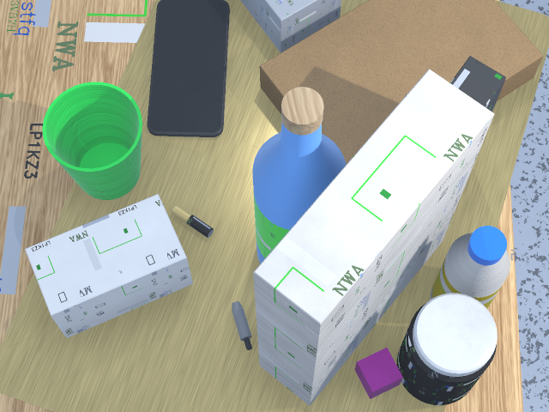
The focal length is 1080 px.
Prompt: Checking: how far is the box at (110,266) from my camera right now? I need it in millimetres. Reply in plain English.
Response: I'd say 958 mm.

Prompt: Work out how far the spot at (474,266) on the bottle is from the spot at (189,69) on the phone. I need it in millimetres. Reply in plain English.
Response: About 382 mm, straight-line.

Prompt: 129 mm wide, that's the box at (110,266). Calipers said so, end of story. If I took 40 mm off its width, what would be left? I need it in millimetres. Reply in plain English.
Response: Going by the figure you gave, it's 89 mm.

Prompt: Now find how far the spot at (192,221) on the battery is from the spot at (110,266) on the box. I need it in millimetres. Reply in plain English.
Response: I get 118 mm.

